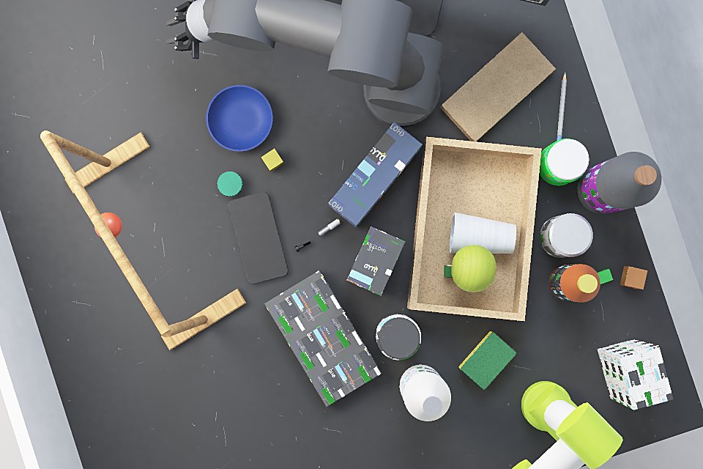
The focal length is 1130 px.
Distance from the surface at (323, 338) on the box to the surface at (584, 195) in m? approximately 0.52m
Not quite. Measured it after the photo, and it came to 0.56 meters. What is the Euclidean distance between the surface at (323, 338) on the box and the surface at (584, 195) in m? 0.56m
